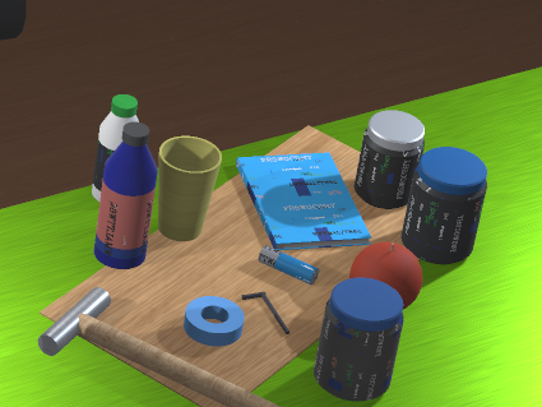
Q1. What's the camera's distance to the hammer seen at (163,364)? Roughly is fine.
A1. approx. 3.2 m

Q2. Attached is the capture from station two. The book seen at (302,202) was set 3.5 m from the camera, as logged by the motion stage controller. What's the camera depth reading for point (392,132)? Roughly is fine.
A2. approx. 3.5 m

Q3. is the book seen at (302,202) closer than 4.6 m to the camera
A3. yes

